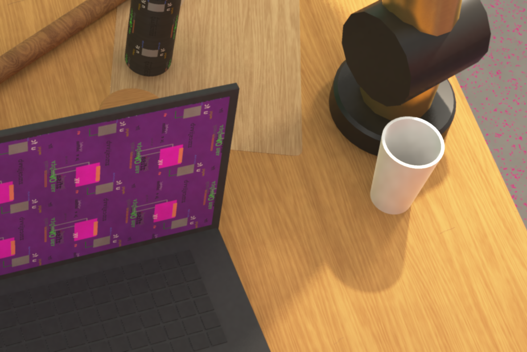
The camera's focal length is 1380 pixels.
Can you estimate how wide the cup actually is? 6 cm
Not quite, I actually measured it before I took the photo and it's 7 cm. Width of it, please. 7 cm
